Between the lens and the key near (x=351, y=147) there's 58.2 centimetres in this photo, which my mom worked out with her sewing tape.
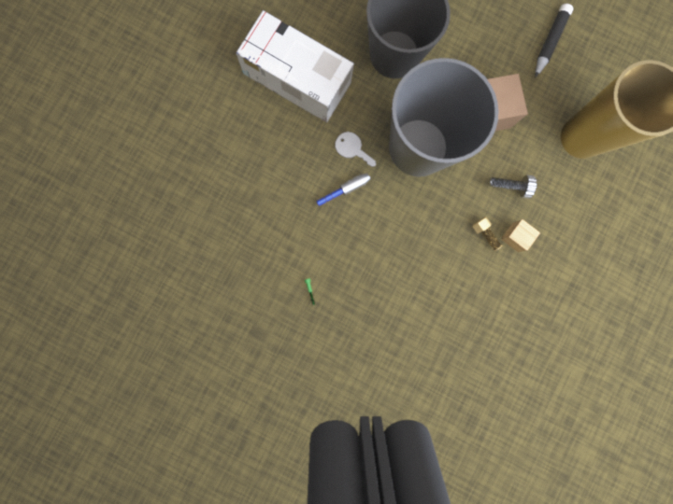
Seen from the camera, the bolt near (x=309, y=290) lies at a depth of 56.5 centimetres.
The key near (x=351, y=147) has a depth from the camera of 58.2 centimetres.
